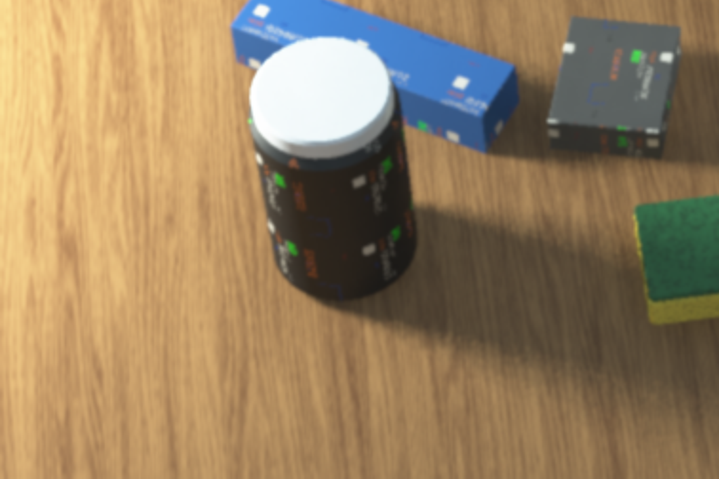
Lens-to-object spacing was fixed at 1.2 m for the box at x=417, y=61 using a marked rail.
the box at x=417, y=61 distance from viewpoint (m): 1.2
